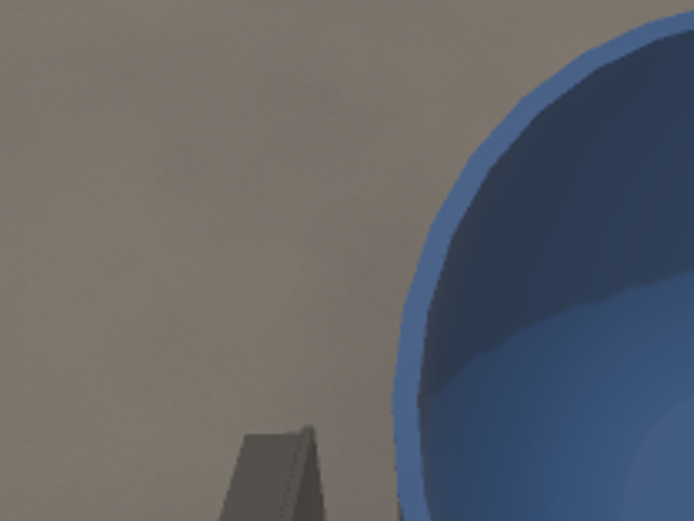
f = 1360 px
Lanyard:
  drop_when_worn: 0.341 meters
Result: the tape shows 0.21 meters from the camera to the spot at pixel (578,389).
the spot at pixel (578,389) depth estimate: 0.21 meters
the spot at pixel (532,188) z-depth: 0.193 meters
